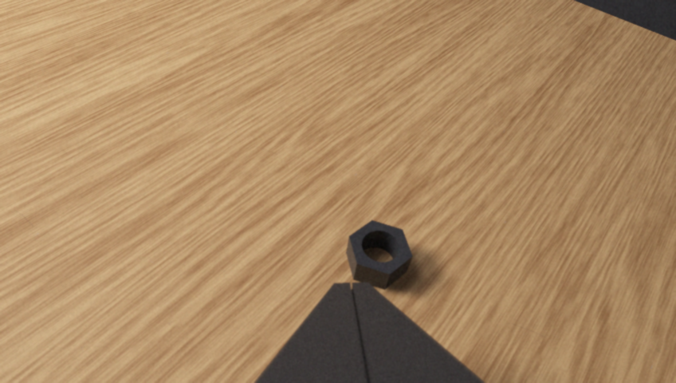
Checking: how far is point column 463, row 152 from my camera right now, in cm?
The distance between the lens and point column 463, row 152 is 28 cm.
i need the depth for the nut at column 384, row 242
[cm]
The nut at column 384, row 242 is at a depth of 22.5 cm.
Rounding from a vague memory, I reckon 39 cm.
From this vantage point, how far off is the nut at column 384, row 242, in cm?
The nut at column 384, row 242 has a depth from the camera of 22.5 cm.
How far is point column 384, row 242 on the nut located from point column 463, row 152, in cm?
As the crow flies, point column 384, row 242 on the nut to point column 463, row 152 is 8.9 cm.
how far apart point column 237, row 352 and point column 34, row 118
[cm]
The distance from point column 237, row 352 to point column 34, row 118 is 18.3 cm.
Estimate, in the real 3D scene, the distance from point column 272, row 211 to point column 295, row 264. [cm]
A string stretched from point column 272, row 211 to point column 295, row 264 would measure 3.3 cm.
